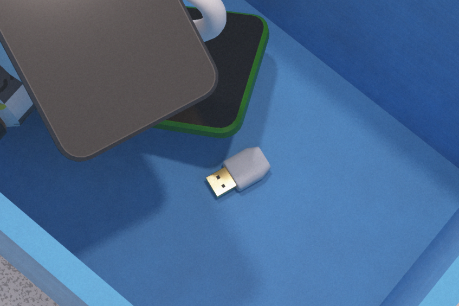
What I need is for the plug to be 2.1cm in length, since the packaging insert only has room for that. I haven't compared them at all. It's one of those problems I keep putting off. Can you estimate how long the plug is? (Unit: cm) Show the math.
Distance ~ 59.6 cm
Edge pixels: (211, 188), (264, 157)
Apparent size = sqrt((264 - 211)**2 + (188 - 157)**2) = 61 px
Focal length ~ 1140 px
Physical size = distance * apparent size / focal length = 59.6 * 61 / 1140 = 3.2 cm
